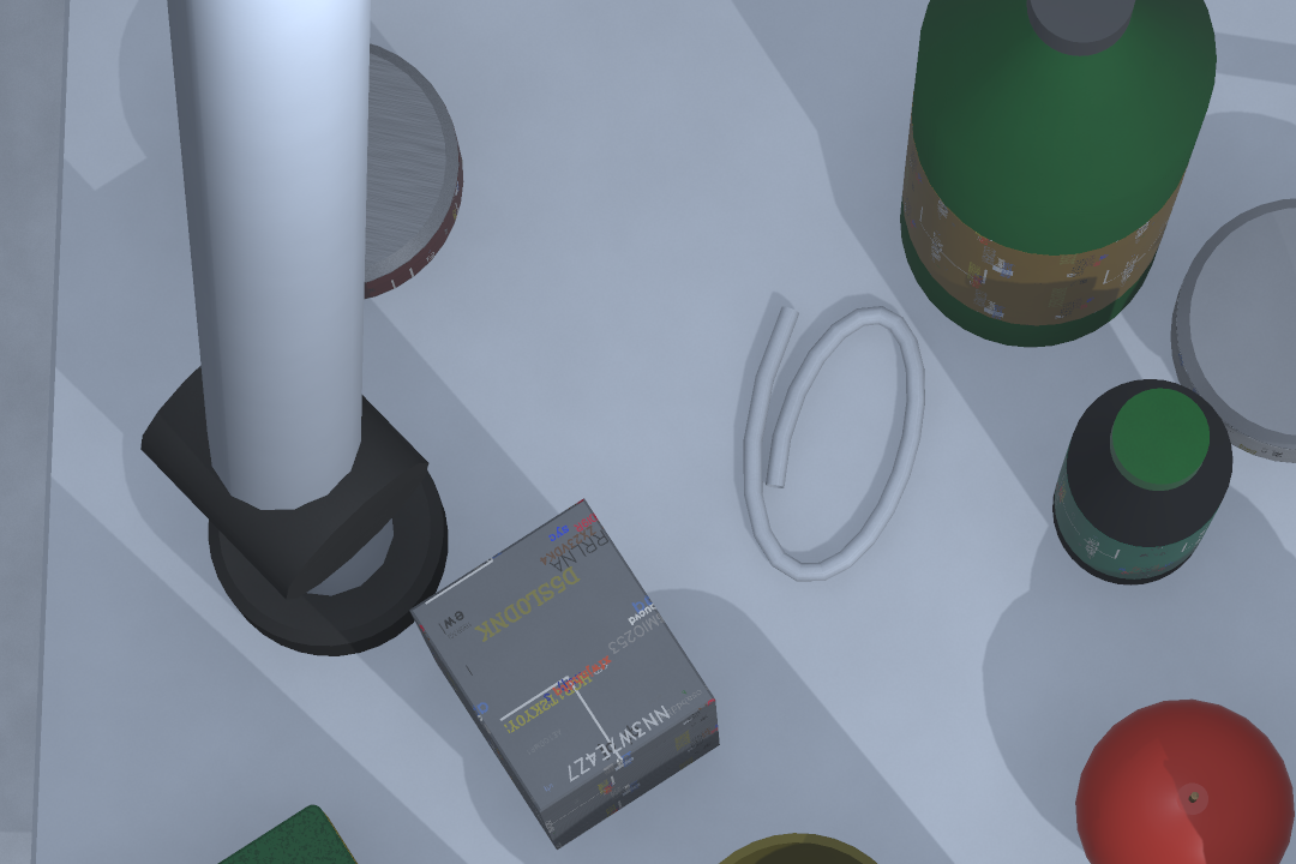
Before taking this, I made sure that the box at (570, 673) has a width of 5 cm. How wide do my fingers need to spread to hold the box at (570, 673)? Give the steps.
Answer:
True size = 5.0 cm (from the question)
So the width is 5.0 cm.
